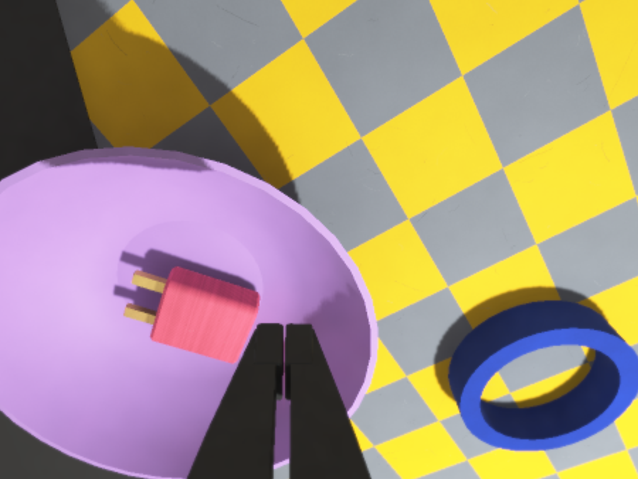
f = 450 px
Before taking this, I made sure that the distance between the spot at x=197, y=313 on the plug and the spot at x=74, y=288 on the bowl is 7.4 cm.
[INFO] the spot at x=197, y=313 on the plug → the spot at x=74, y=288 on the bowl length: 7.4 cm
